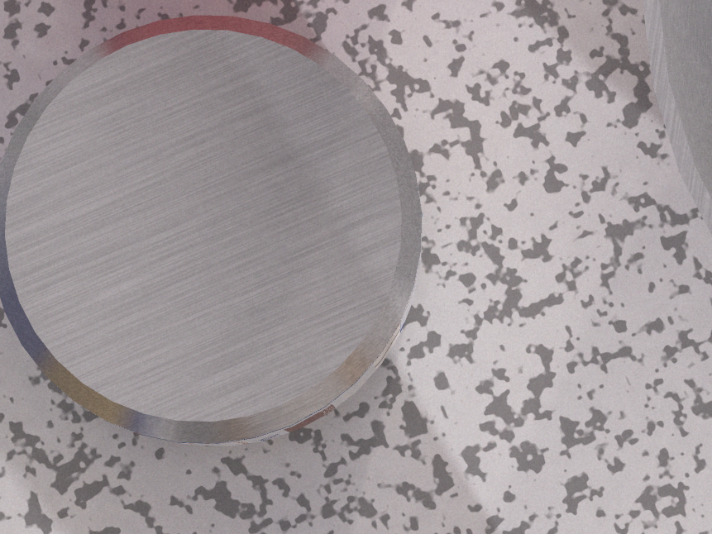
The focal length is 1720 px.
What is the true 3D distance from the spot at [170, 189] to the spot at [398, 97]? 6.2 centimetres
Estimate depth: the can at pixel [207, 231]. 33.5 centimetres
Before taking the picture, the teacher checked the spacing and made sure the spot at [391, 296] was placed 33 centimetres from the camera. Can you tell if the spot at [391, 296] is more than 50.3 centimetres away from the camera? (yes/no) No
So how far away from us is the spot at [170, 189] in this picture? 33.3 centimetres
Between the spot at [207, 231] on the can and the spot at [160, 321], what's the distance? 2 centimetres
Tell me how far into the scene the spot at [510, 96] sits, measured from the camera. 36.9 centimetres
